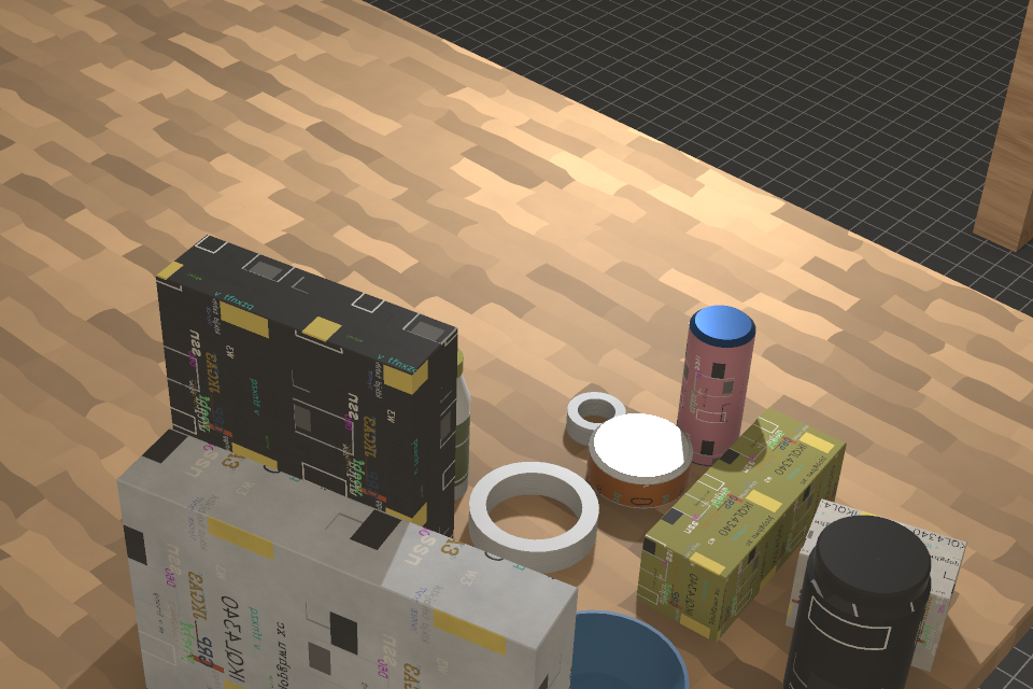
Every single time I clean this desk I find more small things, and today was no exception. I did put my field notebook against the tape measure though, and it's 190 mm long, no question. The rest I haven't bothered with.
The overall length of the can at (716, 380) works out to 138 mm.
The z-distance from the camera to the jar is 1136 mm.
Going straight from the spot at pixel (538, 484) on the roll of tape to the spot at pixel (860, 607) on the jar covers 337 mm.
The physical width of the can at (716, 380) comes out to 52 mm.
